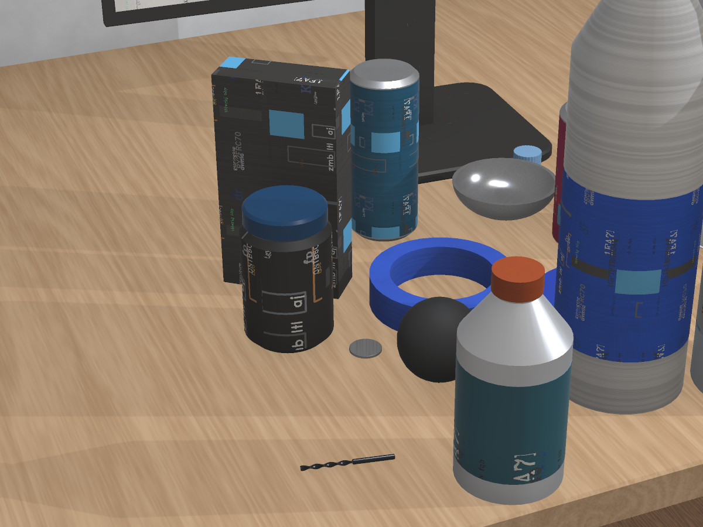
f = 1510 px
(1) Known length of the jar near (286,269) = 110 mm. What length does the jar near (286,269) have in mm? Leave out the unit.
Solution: 110
